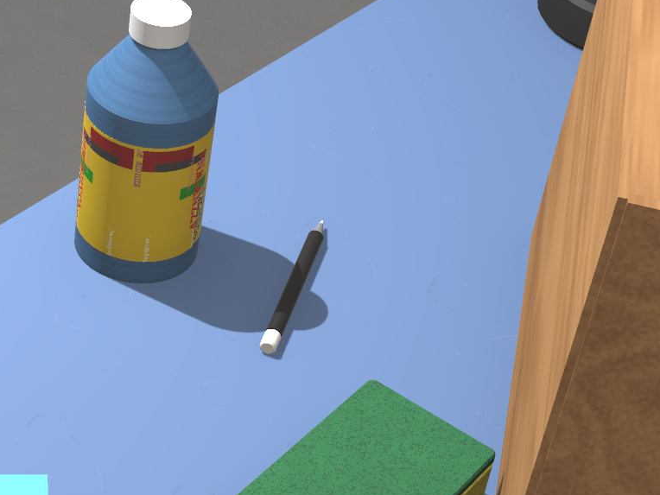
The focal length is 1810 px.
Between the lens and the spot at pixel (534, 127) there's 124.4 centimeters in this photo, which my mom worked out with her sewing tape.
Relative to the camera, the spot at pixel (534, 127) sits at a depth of 124.4 centimeters.
